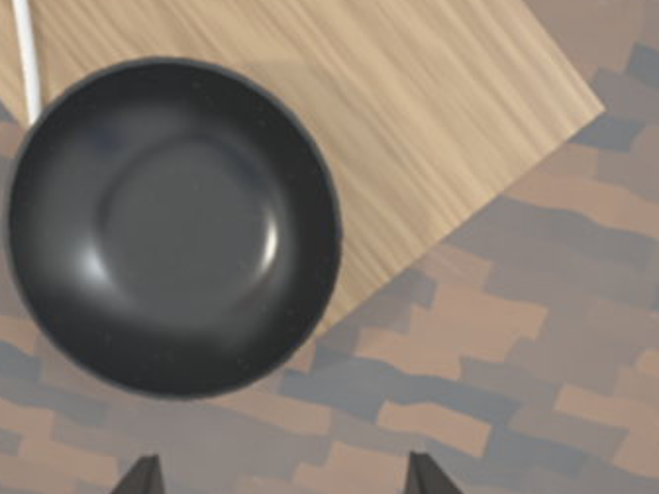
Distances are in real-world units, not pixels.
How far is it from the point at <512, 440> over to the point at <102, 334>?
Estimated: 24.3 cm.
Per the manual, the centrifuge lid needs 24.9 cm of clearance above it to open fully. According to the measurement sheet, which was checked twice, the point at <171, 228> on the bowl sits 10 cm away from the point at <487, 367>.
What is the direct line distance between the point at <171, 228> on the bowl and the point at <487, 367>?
I get 10 cm.
